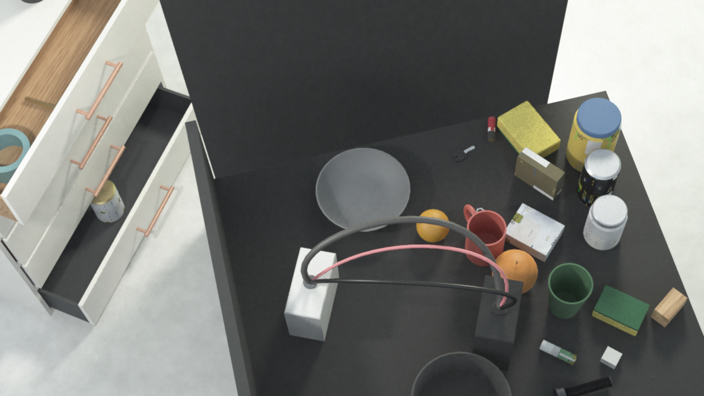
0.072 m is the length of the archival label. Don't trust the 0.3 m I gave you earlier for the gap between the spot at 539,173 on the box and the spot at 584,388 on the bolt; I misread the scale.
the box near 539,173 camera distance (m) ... 2.2
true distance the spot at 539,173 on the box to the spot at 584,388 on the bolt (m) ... 0.4
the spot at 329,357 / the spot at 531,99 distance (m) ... 1
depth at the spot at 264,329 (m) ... 2.1
